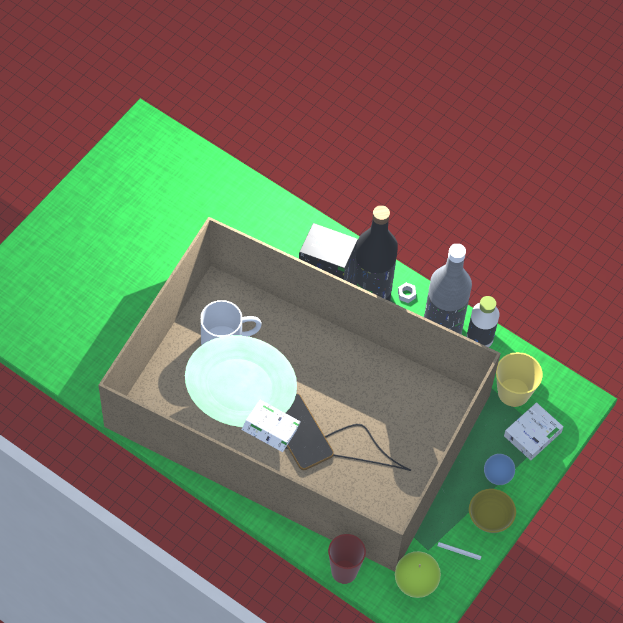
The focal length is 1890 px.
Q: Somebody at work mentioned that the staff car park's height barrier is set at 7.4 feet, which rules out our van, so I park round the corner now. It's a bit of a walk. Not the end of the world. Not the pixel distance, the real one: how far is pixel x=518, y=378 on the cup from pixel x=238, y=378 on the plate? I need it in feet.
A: 1.8
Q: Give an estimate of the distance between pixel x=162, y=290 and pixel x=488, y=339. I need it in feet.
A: 2.1
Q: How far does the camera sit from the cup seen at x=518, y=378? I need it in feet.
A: 11.7
